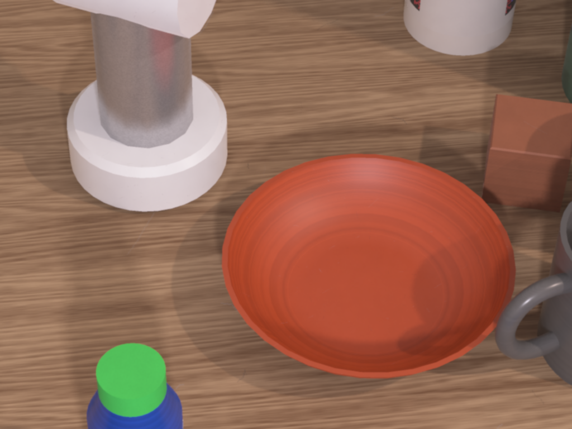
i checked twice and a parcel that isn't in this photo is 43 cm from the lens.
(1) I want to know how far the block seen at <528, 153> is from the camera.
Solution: 86.3 cm
